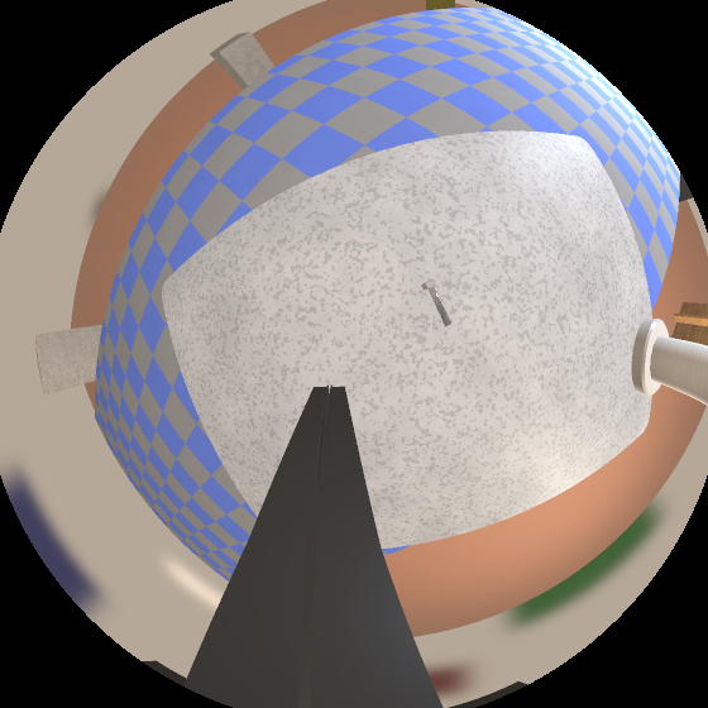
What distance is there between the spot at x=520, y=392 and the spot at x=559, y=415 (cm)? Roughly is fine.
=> The vector from the spot at x=520, y=392 to the spot at x=559, y=415 has a length of 6 centimeters.
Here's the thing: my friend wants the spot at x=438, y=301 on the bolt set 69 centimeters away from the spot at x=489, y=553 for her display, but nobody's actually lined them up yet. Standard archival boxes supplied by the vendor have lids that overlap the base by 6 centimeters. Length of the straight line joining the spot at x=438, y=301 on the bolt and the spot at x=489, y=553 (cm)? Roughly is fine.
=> From the spot at x=438, y=301 on the bolt to the spot at x=489, y=553 it is 231 centimeters.
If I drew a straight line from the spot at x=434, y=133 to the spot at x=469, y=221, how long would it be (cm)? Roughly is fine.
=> Measured point to point, the spot at x=434, y=133 and the spot at x=469, y=221 are 10 centimeters apart.
